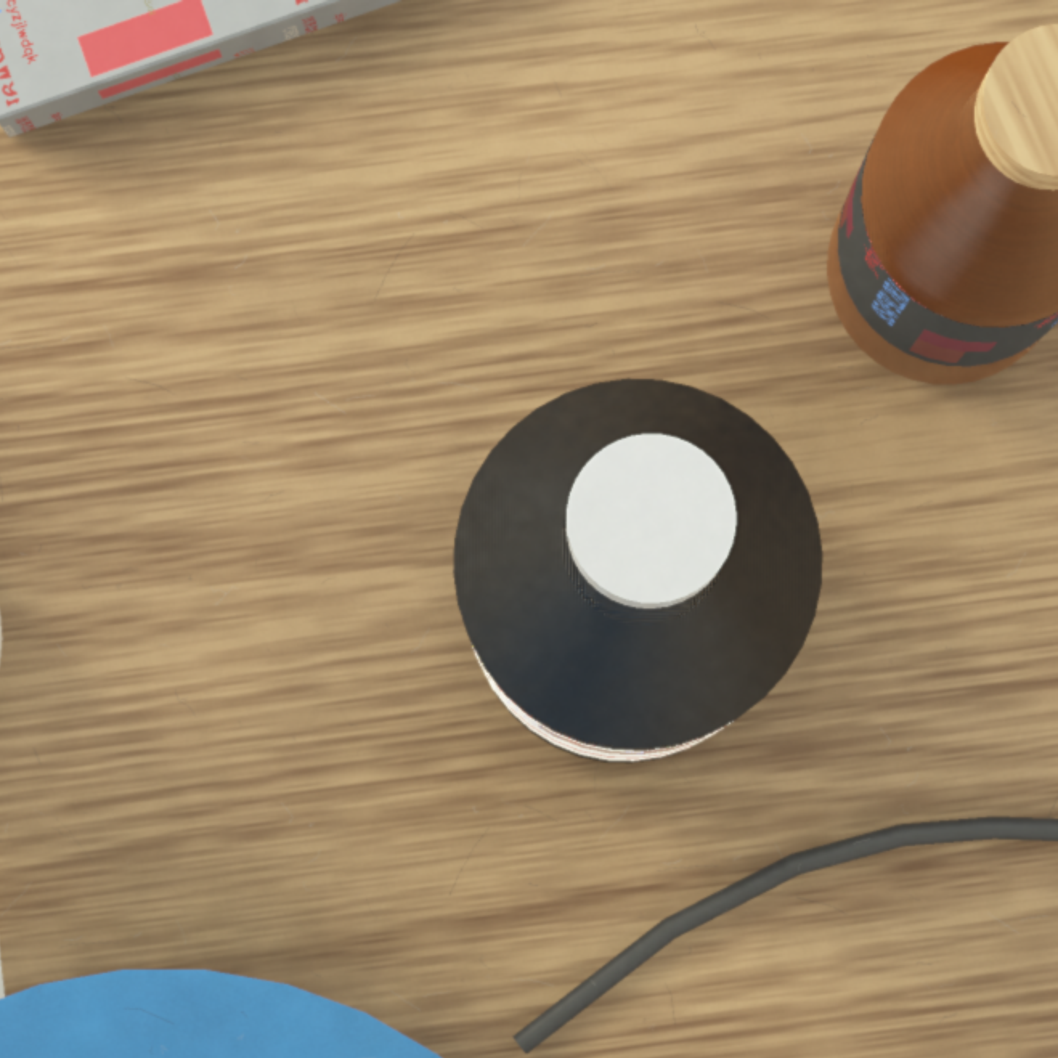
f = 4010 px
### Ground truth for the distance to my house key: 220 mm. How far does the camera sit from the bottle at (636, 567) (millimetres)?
709 mm

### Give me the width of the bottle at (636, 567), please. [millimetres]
76 mm

